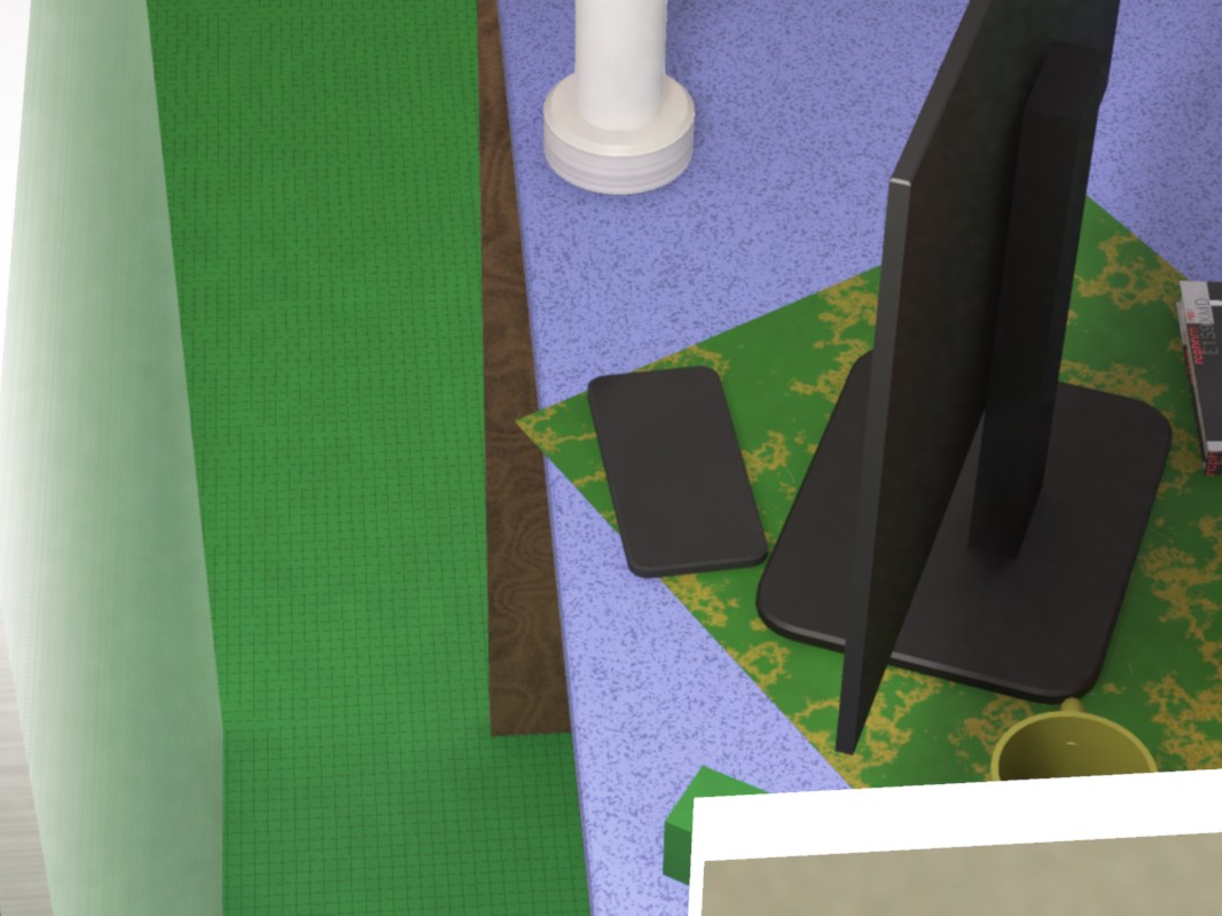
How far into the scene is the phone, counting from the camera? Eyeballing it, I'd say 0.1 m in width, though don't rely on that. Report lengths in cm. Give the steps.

Physical span ≈ 7.1 cm
Edges: (608, 487), (741, 456)
Apparent span = √((741 − 608)² + (487 − 456)²) = 137 px
Focal length ≈ 3170 px
Distance = focal length × physical span ÷ apparent span = 3170 × 7.1 ÷ 137 = 164.3 cm
